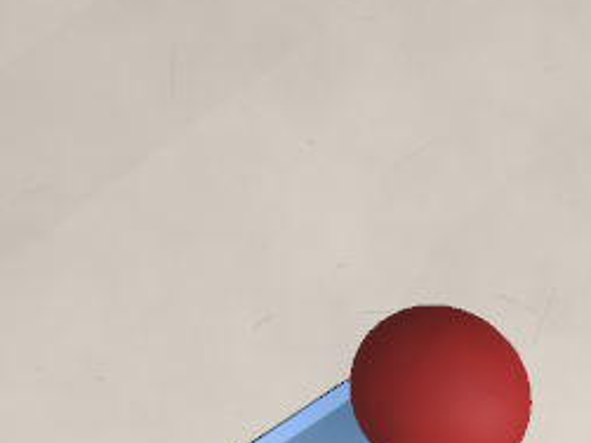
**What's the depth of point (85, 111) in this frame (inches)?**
10.5 in

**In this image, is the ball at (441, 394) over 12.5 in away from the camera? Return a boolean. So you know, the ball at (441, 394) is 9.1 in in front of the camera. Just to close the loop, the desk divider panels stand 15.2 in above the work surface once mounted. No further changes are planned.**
false

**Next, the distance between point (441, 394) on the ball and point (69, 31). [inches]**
8.2 in

